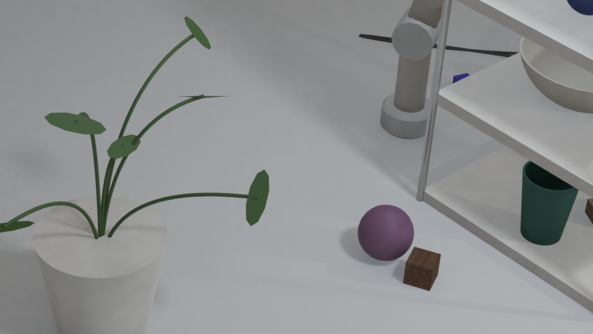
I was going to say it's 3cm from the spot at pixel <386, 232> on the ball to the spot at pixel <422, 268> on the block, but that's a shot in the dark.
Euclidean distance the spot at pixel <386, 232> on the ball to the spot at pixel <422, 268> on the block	6cm
